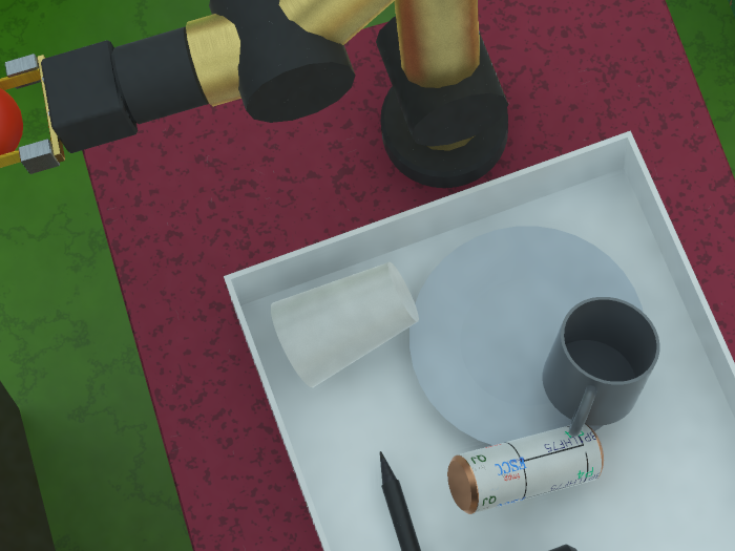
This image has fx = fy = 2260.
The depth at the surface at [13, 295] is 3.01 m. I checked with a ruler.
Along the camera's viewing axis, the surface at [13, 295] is 3.01 m out.
